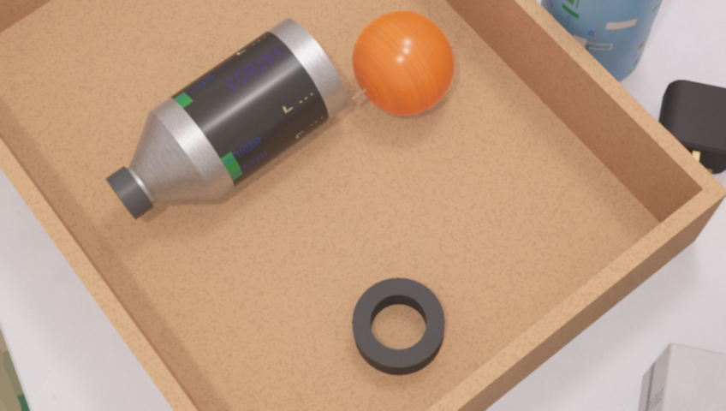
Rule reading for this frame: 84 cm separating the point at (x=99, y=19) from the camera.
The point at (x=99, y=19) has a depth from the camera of 84 cm.
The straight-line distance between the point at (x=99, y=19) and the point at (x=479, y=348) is 39 cm.
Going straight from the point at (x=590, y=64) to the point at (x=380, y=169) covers 17 cm.
